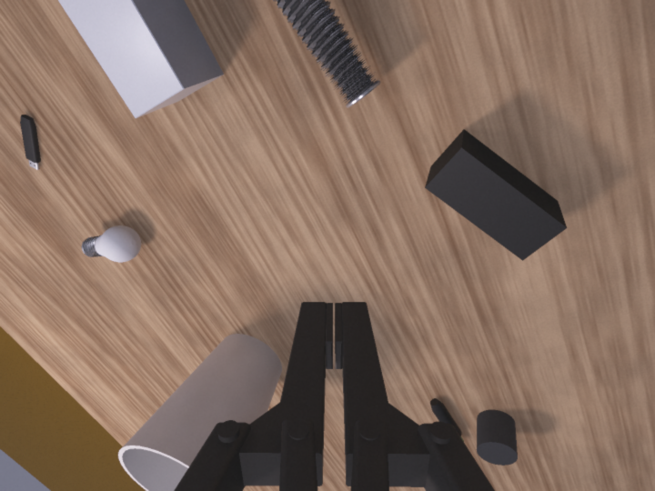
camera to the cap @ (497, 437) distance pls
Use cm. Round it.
28 cm
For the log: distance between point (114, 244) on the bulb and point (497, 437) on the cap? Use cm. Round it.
31 cm
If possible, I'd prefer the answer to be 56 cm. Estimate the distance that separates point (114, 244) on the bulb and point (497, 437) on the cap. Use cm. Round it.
31 cm
